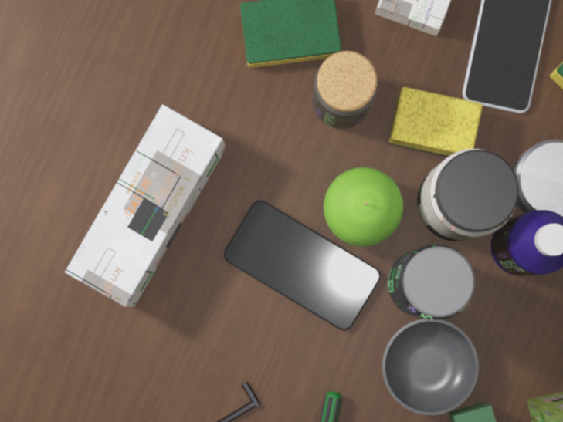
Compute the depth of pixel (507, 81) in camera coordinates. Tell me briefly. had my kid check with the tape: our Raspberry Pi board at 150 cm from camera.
Along the camera's viewing axis, pixel (507, 81) is 111.7 cm out.
